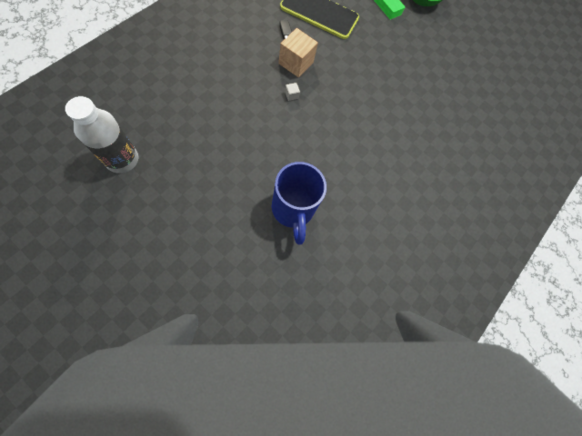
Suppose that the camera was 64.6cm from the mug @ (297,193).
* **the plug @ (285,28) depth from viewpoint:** 76.2cm
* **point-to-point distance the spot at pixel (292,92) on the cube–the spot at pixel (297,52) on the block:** 8.4cm
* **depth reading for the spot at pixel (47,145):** 62.2cm
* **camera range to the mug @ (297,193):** 64.6cm
